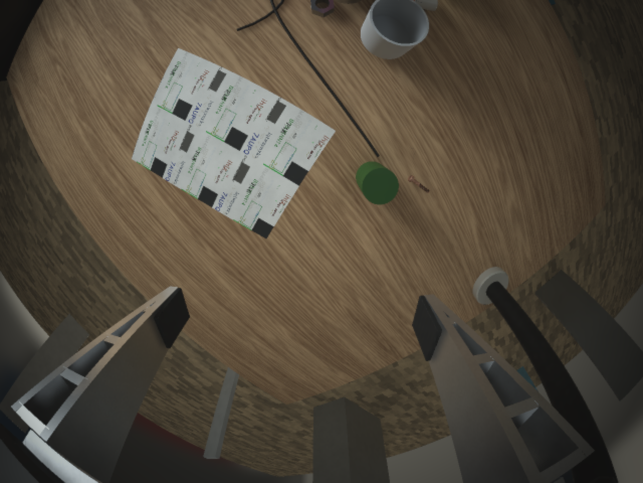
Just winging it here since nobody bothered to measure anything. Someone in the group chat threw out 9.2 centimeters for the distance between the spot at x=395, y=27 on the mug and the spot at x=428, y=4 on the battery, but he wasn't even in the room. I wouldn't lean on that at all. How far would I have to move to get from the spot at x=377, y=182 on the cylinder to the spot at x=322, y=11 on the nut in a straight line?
~26.4 centimeters
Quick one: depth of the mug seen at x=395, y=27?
~27.6 centimeters
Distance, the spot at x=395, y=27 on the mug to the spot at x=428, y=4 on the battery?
~6.9 centimeters
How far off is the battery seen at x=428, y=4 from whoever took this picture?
~24 centimeters
